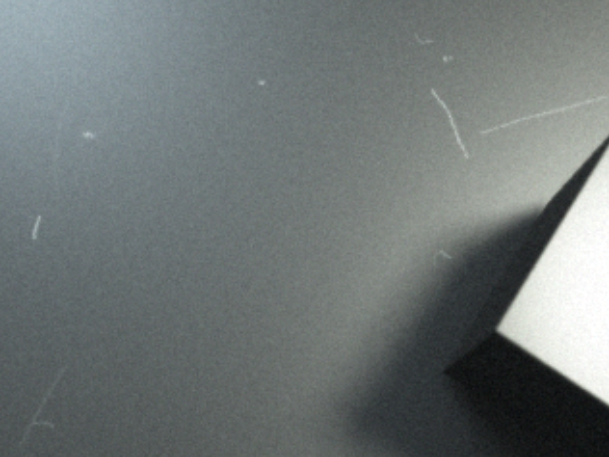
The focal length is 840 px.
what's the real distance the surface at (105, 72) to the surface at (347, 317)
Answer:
66 millimeters
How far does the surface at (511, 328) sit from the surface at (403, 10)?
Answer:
86 millimeters
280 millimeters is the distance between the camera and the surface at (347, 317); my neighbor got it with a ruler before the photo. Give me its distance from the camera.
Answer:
280 millimeters
